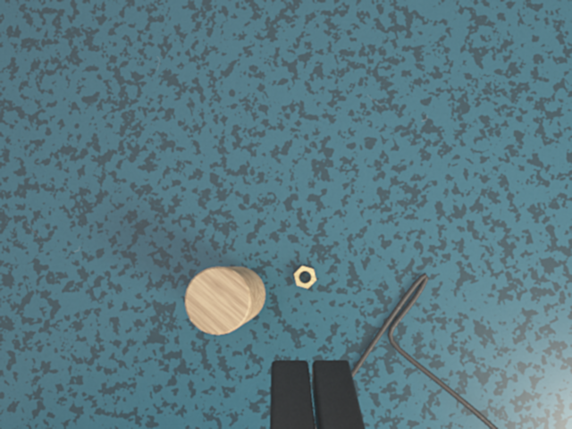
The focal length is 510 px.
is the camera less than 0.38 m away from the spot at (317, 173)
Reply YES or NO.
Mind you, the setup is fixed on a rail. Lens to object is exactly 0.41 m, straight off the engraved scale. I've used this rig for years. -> NO
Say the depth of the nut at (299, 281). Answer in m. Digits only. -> 0.395
